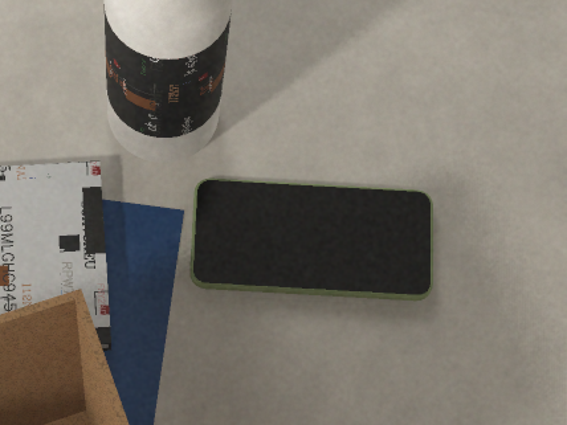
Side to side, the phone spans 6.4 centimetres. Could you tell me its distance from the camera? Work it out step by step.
Real span ≈ 6.4 cm (given)
Endpoints: (310, 295), (316, 185)
Apparent span = √((316 − 310)² + (295 − 185)²) = 110 px
Focal length ≈ 1640 px
Distance = focal length × real span / apparent span = 1640 × 6.4 / 110 = 95.4 cm
